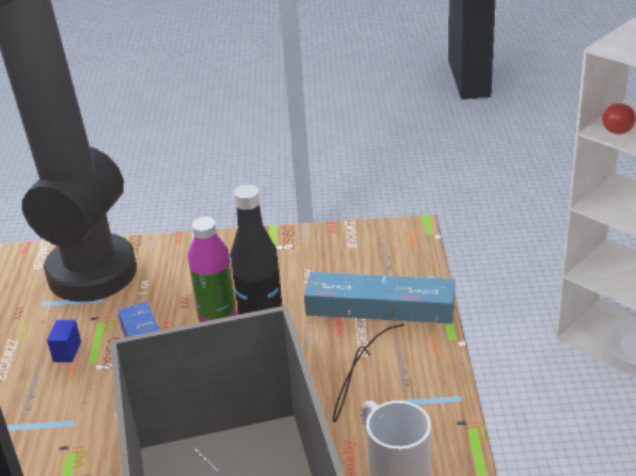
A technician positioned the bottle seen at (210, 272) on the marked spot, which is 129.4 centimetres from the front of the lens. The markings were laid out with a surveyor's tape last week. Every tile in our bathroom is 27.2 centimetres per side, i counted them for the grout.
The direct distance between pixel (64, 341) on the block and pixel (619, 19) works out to 330.1 centimetres.
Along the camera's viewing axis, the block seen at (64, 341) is 128.8 centimetres out.
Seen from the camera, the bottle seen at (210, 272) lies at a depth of 129.4 centimetres.
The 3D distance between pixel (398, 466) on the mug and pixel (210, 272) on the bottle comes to 38.5 centimetres.
